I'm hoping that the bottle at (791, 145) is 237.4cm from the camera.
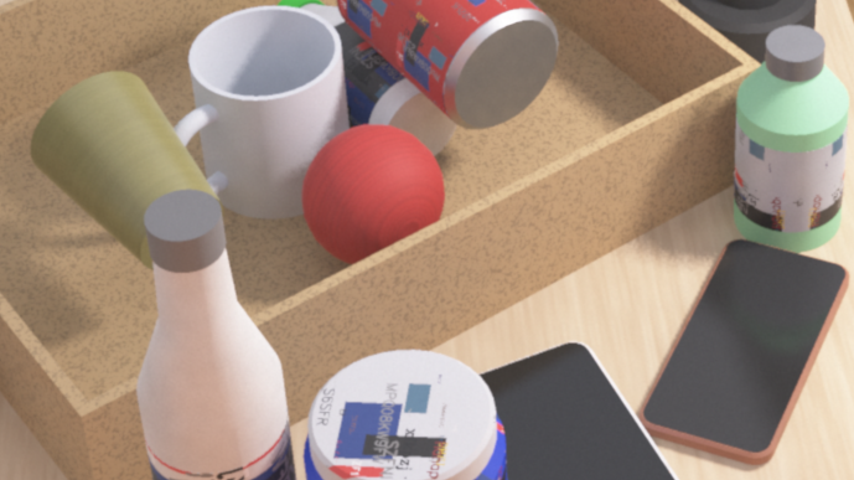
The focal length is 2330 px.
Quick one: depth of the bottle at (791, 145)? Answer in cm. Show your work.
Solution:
Real size ≈ 5.6 cm
Endpoints: (736, 135), (846, 141)
Size in pixels = √((846 − 736)² + (141 − 135)²) = 110 px
Distance = focal length × real size ÷ size in pixels = 2330 × 5.6 ÷ 110 = 118.6 cm
